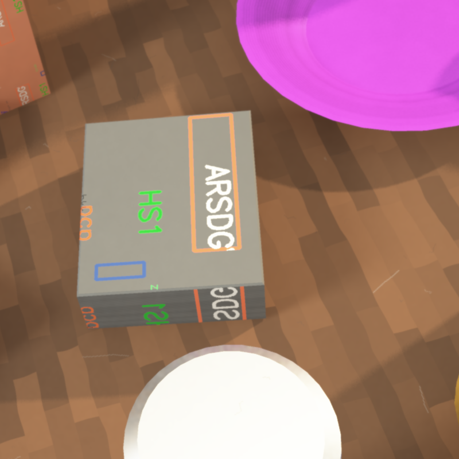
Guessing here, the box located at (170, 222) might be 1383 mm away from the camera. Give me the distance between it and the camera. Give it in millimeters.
Roughly 404 mm.
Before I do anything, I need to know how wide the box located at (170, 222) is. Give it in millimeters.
Roughly 74 mm.
